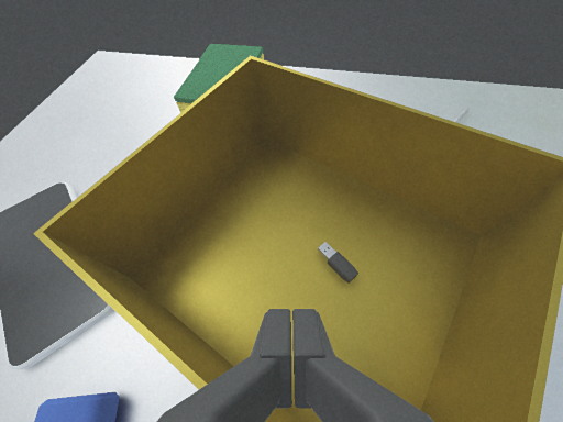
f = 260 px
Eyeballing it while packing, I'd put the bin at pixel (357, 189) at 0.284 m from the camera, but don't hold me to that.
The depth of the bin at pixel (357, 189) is 0.239 m.
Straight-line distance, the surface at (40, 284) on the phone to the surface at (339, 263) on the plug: 0.233 m.
